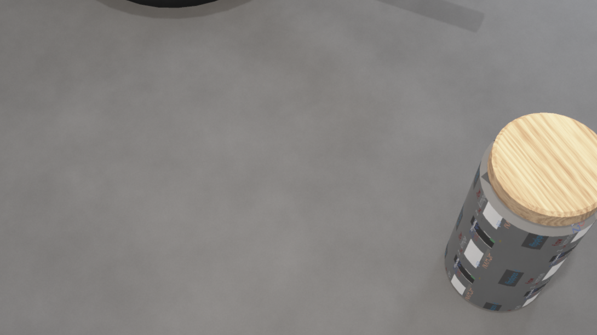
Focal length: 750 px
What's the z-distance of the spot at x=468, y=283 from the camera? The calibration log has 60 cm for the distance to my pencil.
49.7 cm.
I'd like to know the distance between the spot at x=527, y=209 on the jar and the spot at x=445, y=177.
17.6 cm.
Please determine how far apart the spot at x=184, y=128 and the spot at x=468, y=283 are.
24.7 cm.
